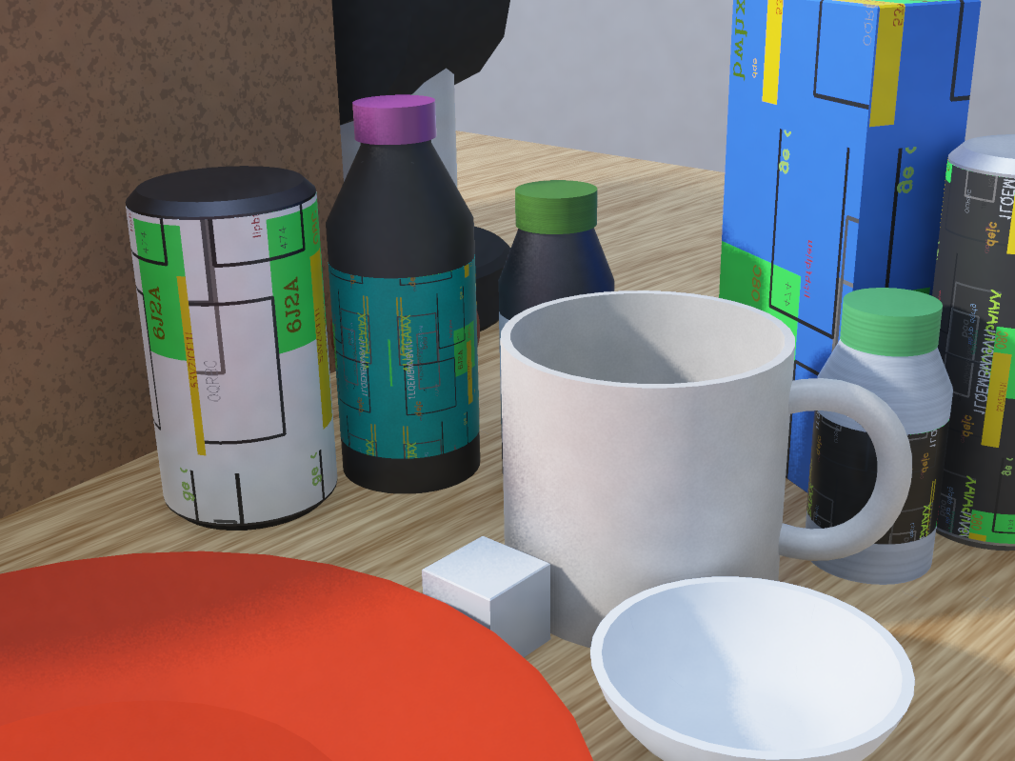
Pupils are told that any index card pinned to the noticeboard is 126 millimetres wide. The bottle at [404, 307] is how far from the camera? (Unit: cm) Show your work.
Actual size ~ 14.9 cm
Edges: (395, 95), (408, 494)
Apparent size = sqrt((408 - 395)**2 + (494 - 95)**2) = 399 px
Focal length ~ 1240 px
Depth = focal length * actual size / apparent size = 1240 * 14.9 / 399 = 46.3 cm
